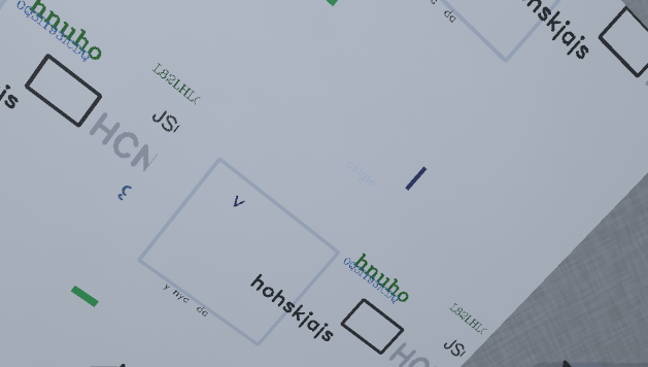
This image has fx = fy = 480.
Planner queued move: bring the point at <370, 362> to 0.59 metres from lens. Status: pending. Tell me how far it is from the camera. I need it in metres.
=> About 0.177 m from the camera.
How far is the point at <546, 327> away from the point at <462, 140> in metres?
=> About 0.079 m, straight-line.
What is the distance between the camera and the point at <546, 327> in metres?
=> Maybe 0.177 m.
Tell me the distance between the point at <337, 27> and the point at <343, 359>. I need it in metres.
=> I get 0.117 m.
